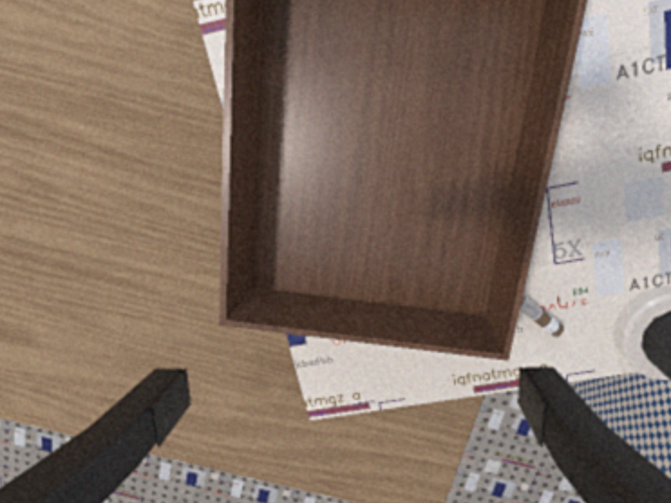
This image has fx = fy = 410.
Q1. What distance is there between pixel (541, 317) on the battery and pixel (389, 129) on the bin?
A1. about 8.9 inches

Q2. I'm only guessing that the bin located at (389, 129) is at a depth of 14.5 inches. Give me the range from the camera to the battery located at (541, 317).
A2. about 14.8 inches

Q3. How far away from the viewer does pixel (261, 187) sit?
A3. about 15.2 inches

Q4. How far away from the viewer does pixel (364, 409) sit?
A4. about 17.6 inches

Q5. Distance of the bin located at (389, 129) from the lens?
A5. about 14 inches

